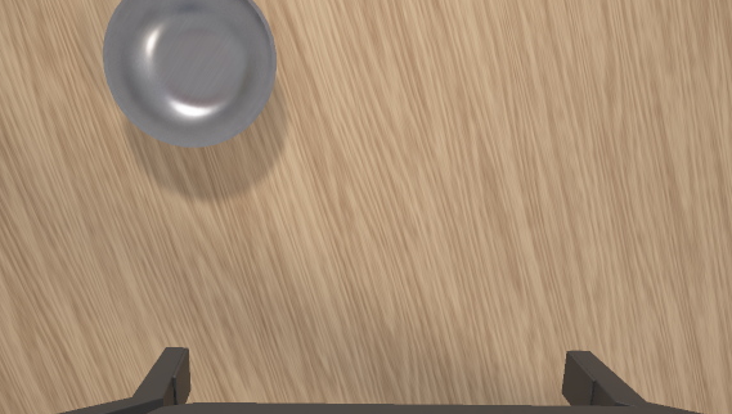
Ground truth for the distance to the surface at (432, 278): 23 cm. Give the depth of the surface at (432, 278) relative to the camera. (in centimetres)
It's 23 cm, as stated.

